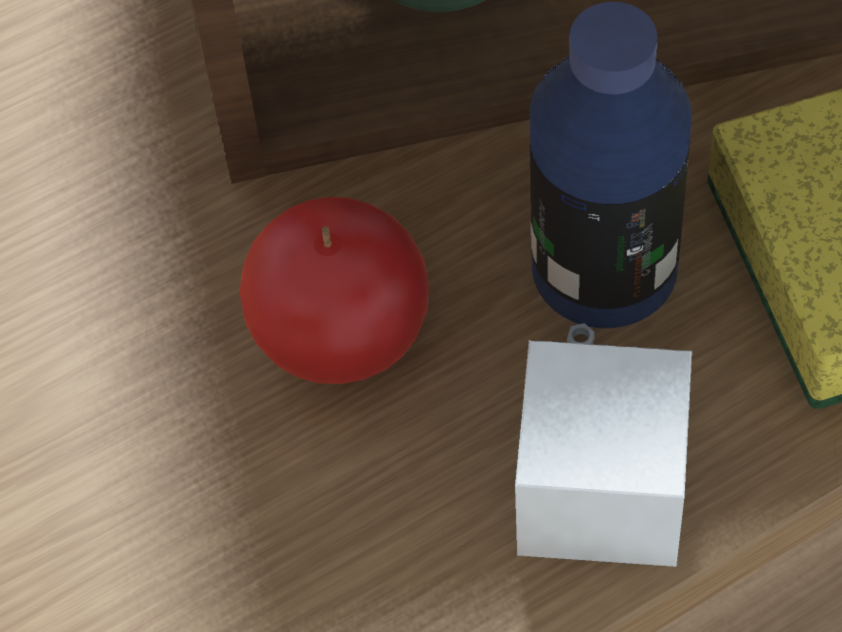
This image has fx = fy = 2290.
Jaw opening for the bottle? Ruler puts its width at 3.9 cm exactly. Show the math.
Physical span ≈ 3.9 cm (your figure)
No estimate is needed, so the answer is 3.9 cm.
